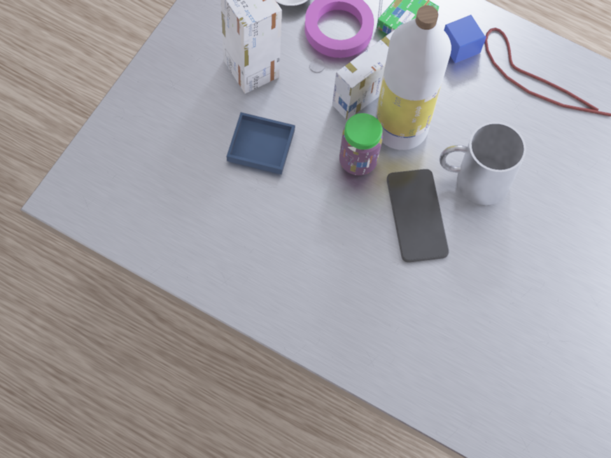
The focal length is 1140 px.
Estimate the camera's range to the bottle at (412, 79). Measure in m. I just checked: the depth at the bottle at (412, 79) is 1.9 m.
1.9 m, going by the figure you gave.
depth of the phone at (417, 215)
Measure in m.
2.06 m.
